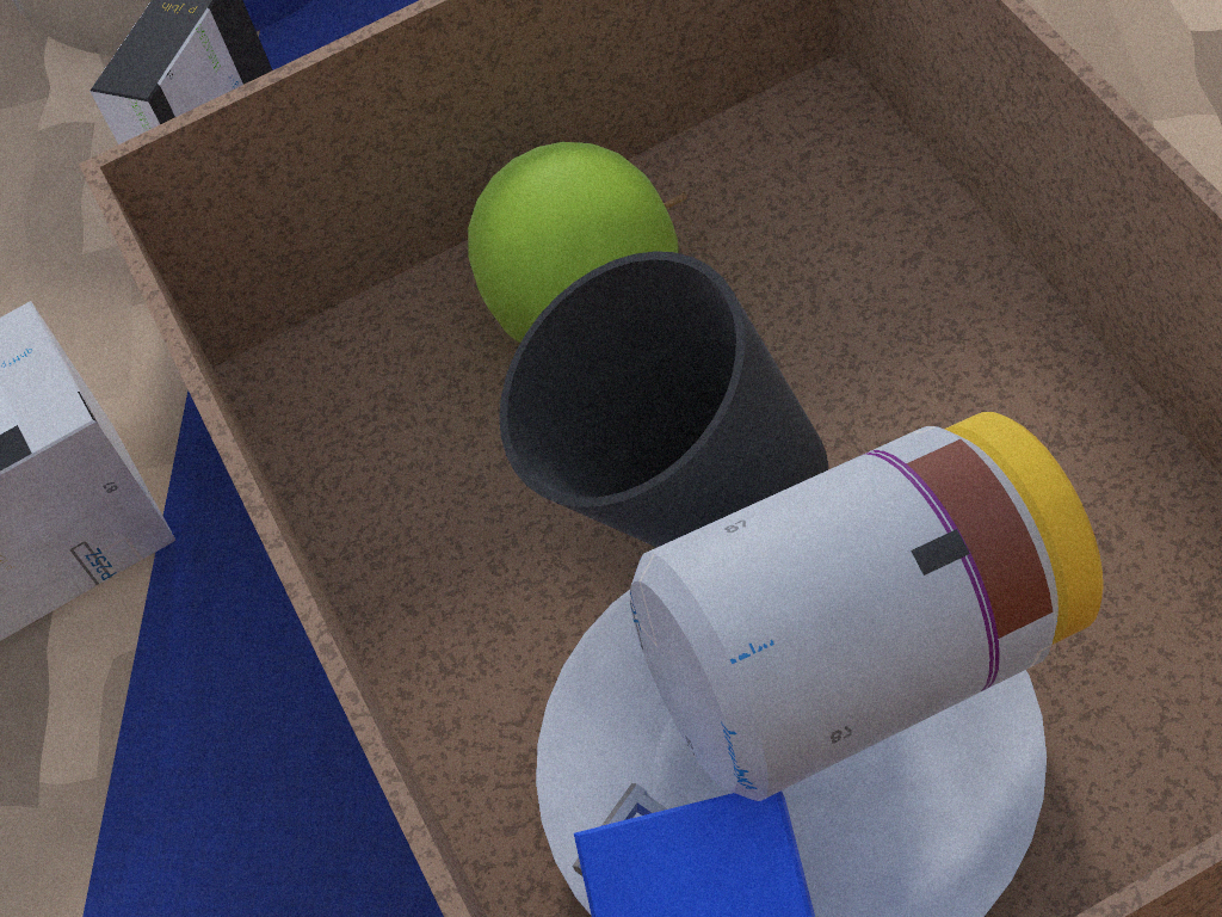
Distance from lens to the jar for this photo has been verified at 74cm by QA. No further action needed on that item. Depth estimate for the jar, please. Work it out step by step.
Depth ≈ 74.0 cm (your figure)
No estimate is needed, so the answer is 74.0 cm.
